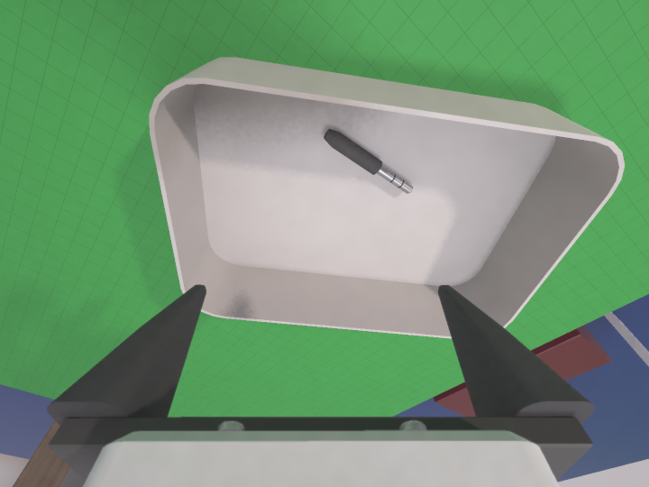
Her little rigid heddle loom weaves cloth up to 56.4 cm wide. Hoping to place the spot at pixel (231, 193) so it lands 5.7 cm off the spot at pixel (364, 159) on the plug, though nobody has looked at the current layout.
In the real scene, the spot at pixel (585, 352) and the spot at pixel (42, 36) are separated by 180.3 cm, point to point.
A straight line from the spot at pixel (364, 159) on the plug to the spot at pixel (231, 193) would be 9.8 cm long.
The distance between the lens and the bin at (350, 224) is 24.5 cm.
